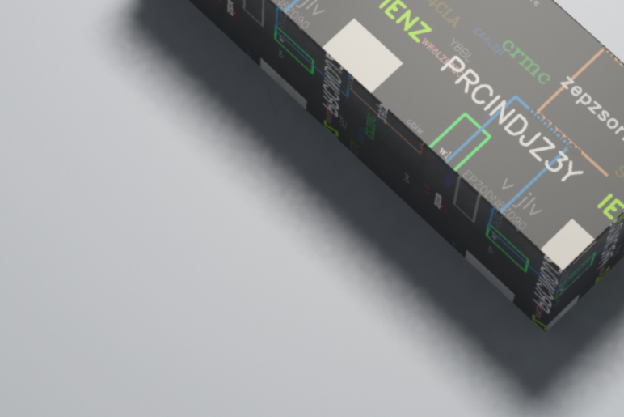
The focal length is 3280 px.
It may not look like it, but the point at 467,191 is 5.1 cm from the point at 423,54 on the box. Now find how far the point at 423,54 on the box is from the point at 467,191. 5.1 cm
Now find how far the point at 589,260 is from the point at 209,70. around 16.6 cm
